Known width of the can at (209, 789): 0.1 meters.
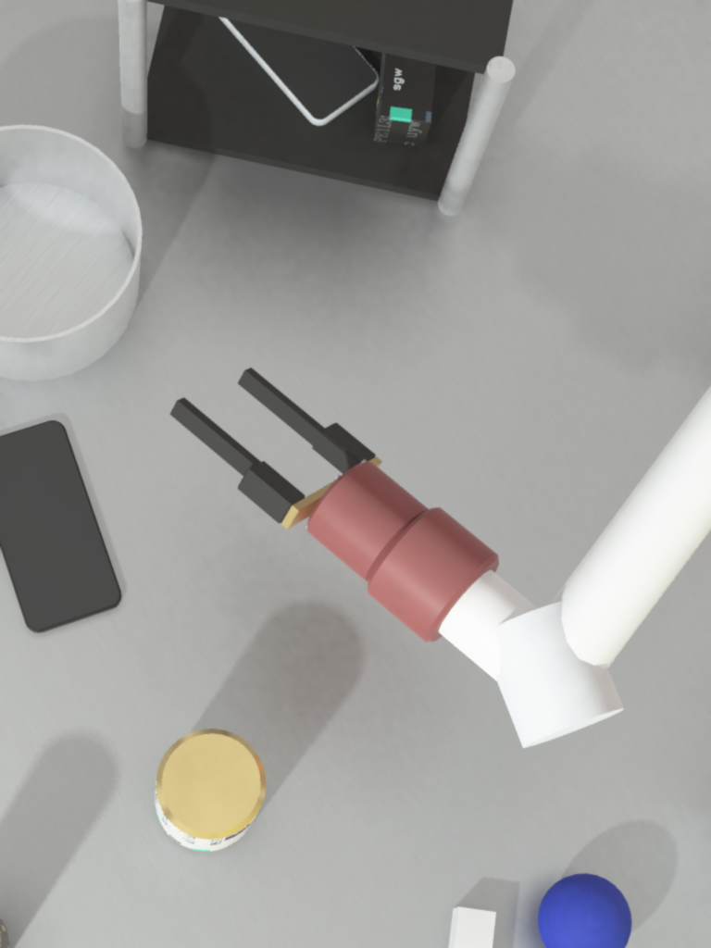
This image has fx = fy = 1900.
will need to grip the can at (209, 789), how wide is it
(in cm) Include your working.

Physical span ~ 10.0 cm (from the question)
Answer: 10.0 cm
